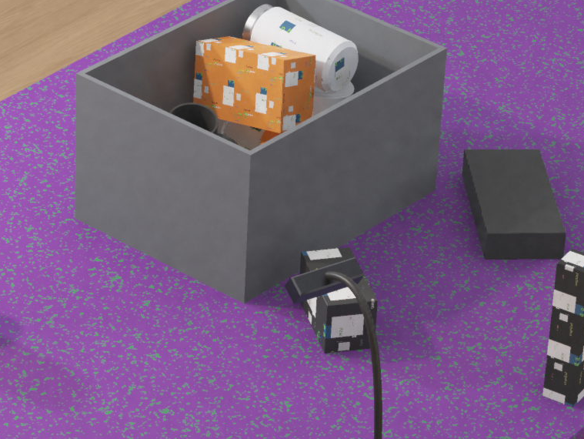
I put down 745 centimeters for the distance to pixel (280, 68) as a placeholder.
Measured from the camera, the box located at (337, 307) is 368 centimeters away.
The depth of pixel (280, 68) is 390 centimeters.
